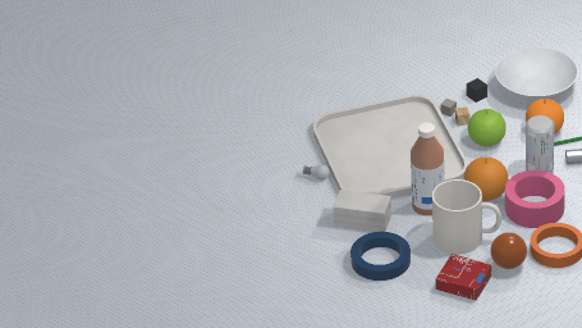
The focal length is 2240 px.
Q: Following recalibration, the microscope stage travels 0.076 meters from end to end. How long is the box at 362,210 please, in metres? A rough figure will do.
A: Approximately 0.1 meters
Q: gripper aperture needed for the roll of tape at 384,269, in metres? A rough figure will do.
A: Approximately 0.1 meters
